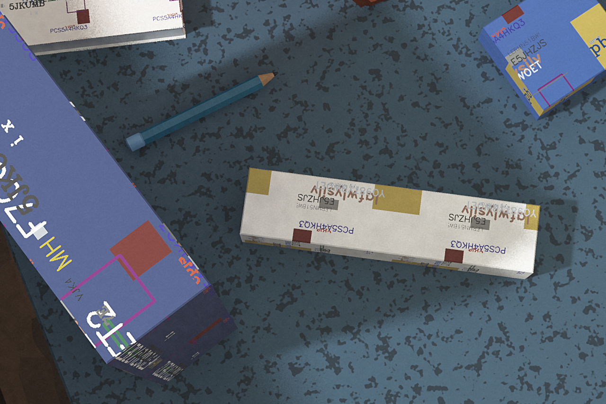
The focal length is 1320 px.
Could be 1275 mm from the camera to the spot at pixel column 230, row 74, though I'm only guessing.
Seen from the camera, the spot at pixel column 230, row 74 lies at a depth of 918 mm.
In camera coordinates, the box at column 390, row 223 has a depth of 862 mm.
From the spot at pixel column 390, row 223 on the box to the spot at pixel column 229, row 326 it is 124 mm.
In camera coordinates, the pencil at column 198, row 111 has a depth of 904 mm.
